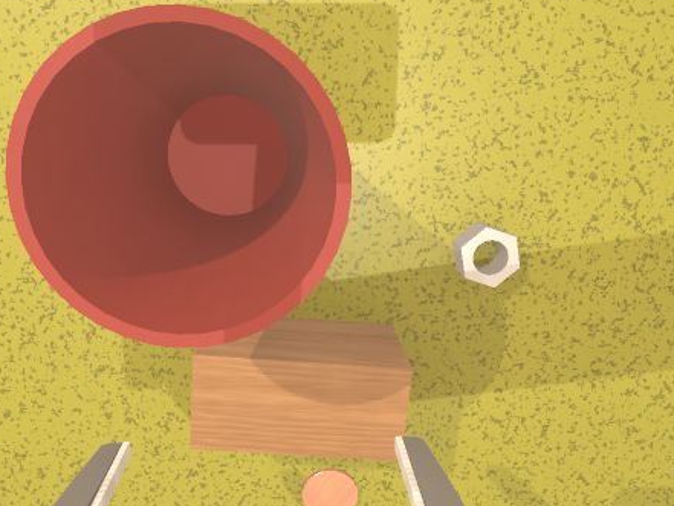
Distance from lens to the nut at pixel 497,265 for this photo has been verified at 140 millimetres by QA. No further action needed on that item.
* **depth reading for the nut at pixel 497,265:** 140 millimetres
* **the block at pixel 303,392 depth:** 120 millimetres
